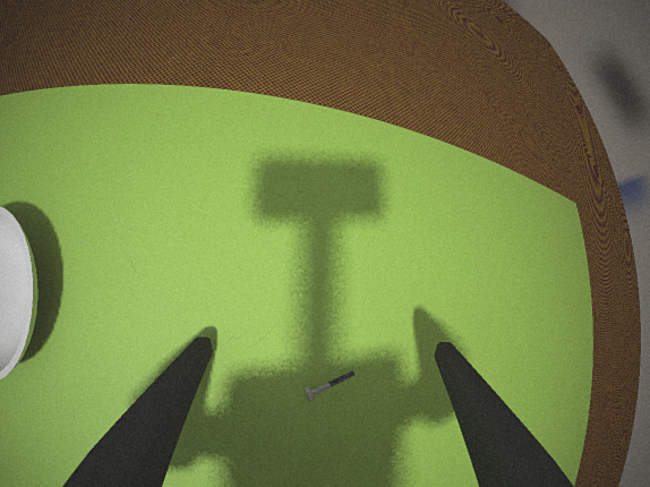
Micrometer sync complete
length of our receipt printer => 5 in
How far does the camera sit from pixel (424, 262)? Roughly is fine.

Approx. 6 in.

